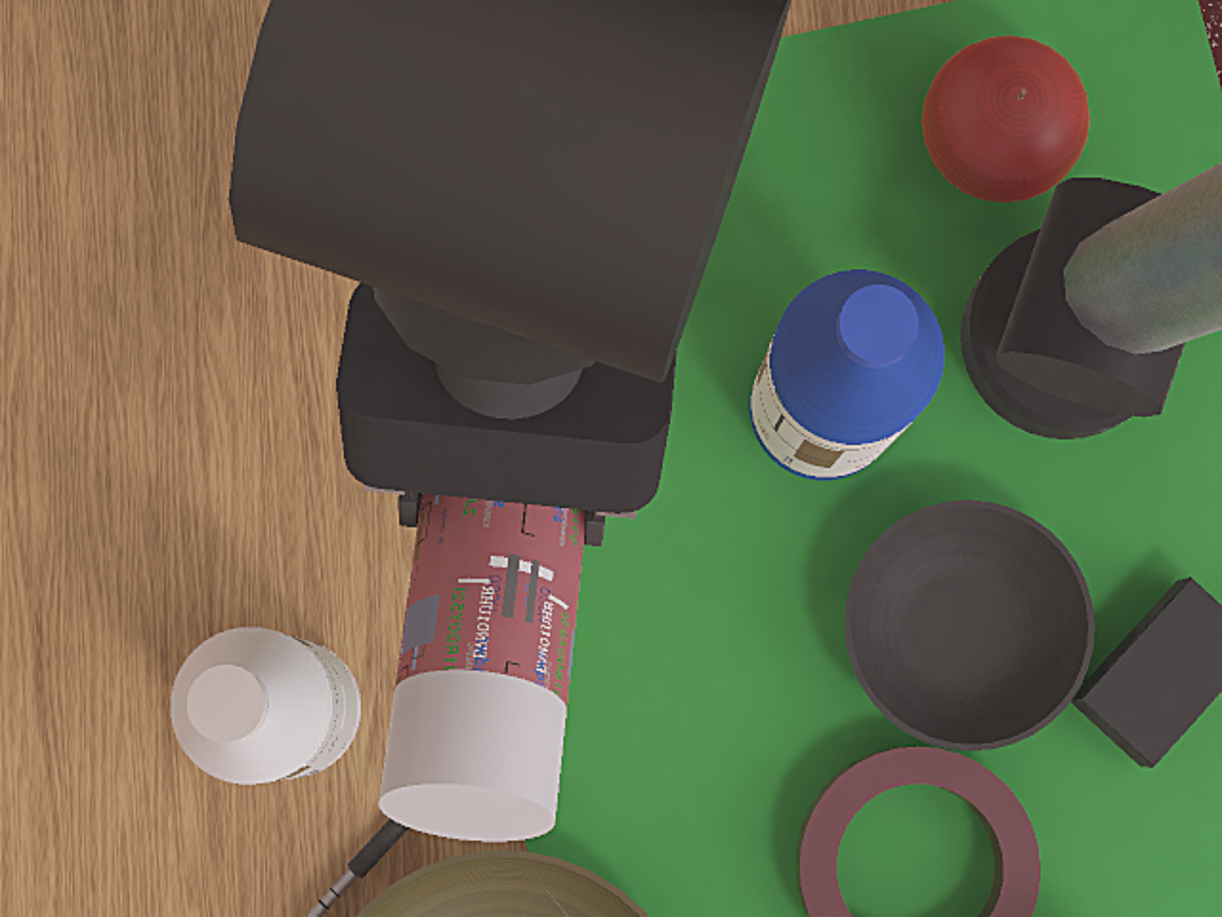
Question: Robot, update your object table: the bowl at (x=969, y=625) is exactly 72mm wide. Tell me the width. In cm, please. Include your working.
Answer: True size ≈ 7.2 cm (given)
Answer: 7.2 cm
